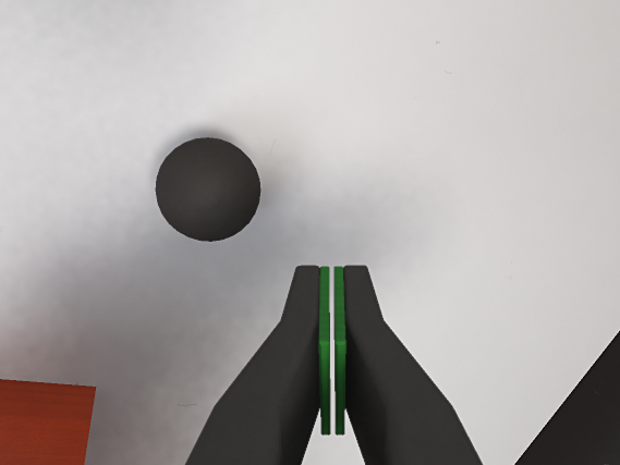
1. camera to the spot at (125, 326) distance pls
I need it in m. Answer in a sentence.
The distance from the camera to the spot at (125, 326) is 0.192 meters.
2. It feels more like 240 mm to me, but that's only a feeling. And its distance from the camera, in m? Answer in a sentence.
The spot at (125, 326) sits 0.192 meters from the camera.
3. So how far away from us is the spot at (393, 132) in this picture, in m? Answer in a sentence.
The spot at (393, 132) sits 0.198 meters from the camera.
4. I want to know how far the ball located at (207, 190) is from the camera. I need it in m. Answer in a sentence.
The z-distance from the camera to the ball located at (207, 190) is 0.155 meters.
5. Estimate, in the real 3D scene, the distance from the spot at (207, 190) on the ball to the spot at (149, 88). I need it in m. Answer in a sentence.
The straight-line distance between the spot at (207, 190) on the ball and the spot at (149, 88) is 0.042 meters.
